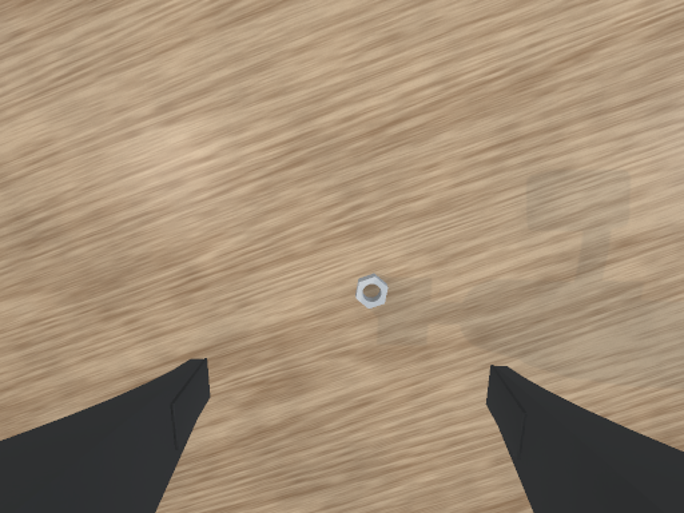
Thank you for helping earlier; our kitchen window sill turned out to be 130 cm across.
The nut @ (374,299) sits 25.4 cm from the camera.
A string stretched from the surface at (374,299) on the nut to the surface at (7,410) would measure 28 cm.
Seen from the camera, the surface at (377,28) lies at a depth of 22.9 cm.
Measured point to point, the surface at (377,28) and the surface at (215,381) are 25.6 cm apart.
